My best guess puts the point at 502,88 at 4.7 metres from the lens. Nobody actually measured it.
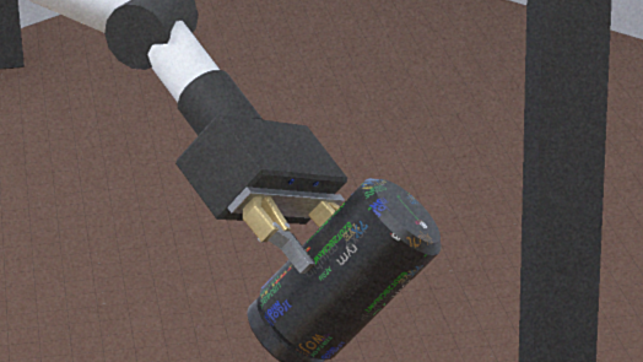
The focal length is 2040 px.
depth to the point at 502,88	4.6 metres.
